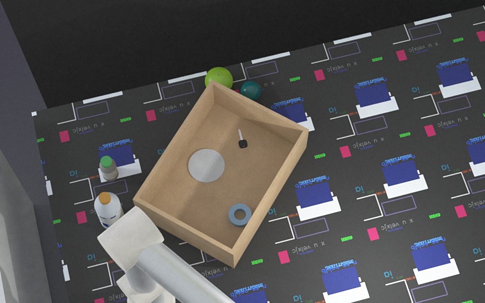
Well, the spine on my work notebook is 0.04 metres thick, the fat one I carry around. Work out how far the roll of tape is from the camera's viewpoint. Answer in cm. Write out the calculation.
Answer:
Real size ≈ 5.8 cm
Edge pixels: (230, 209), (248, 220)
Apparent size = √((248 - 230)² + (220 - 209)²) = 21 px
Focal length ≈ 950 px
Distance from the camera = focal length × real size / apparent size = 950 × 5.8 / 21 = 262.4 cm
